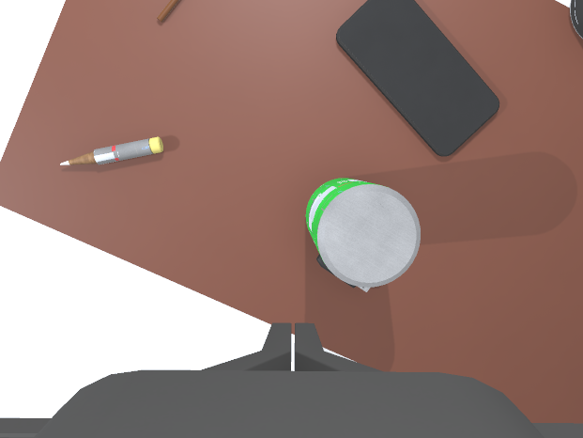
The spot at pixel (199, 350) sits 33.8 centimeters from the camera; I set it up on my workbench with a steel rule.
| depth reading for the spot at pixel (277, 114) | 31.8 centimeters |
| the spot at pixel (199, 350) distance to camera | 33.8 centimeters |
